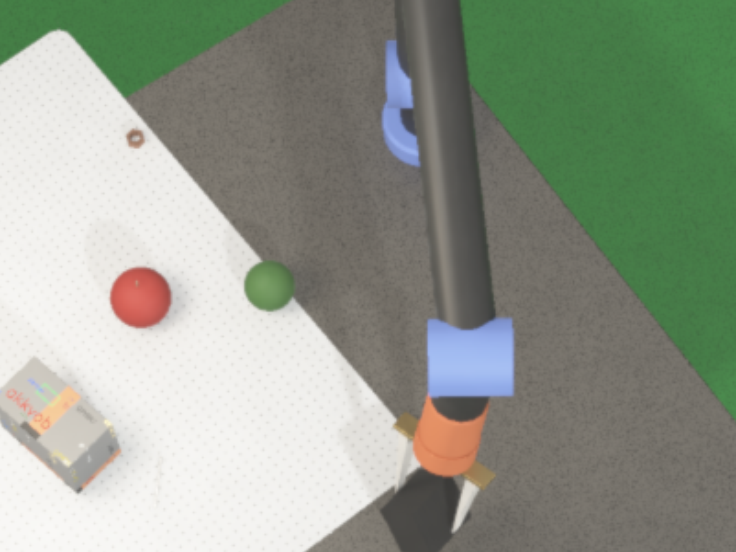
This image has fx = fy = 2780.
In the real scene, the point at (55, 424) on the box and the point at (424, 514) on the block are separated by 0.41 m, point to point.
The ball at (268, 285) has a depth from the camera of 3.04 m.
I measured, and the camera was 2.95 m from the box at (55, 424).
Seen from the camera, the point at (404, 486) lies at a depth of 2.91 m.
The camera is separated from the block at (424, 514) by 2.87 m.
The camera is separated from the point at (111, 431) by 2.96 m.
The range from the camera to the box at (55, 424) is 2.95 m.
